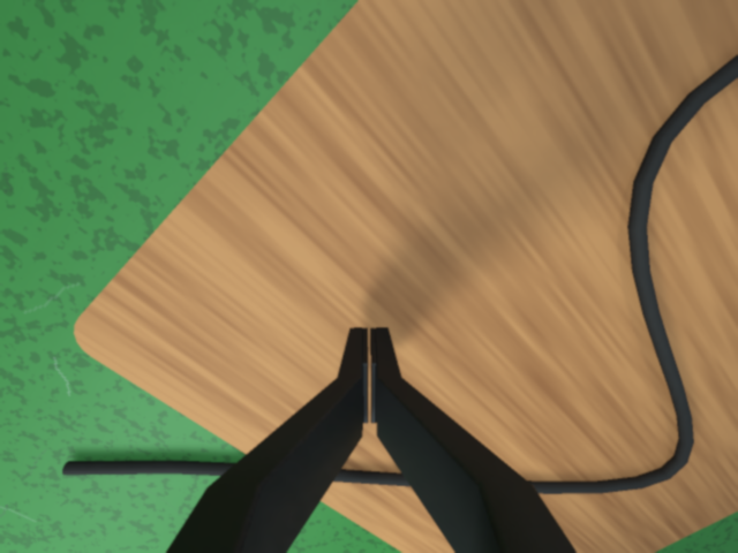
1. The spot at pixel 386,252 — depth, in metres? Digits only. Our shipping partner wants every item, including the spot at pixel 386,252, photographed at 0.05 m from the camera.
0.11
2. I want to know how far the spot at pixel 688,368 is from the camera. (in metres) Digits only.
0.14
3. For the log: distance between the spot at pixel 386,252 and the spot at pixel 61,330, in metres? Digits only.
0.11
